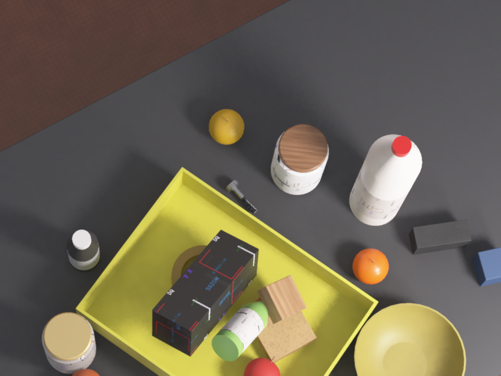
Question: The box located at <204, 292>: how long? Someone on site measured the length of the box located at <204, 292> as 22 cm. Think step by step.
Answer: Real size = 22.0 cm (from the question)
No estimate is needed, so the answer is 22.0 cm.
